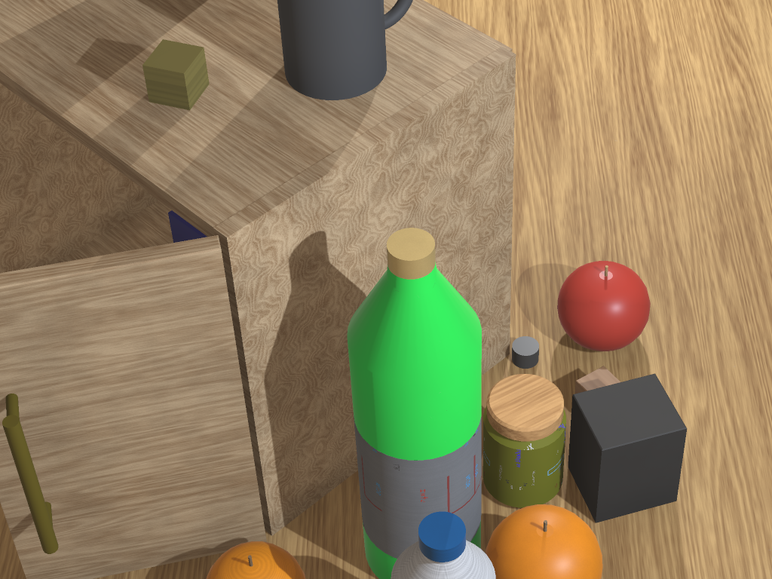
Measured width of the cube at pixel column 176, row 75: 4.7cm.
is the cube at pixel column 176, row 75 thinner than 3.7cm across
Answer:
No.
